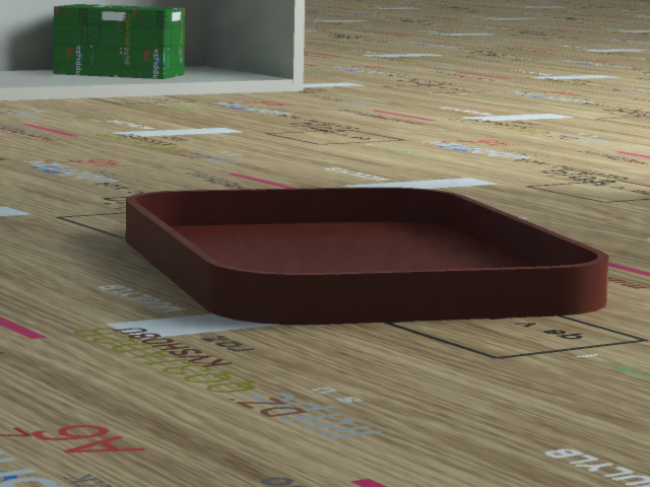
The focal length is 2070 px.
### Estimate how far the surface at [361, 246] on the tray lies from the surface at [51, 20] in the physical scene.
Looks like 45.8 inches.

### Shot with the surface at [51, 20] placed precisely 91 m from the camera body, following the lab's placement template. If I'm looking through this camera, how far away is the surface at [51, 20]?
Roughly 90.8 inches. The 91 m figure must have the wrong number or unit.

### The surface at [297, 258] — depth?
46 inches.

